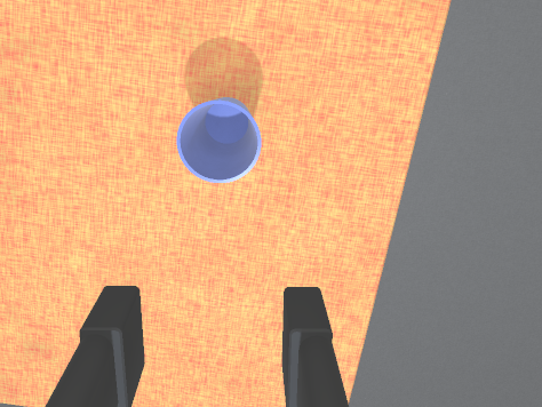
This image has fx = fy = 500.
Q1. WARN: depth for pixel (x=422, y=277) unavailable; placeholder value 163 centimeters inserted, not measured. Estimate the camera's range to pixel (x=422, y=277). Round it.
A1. Depth: 138 centimeters.

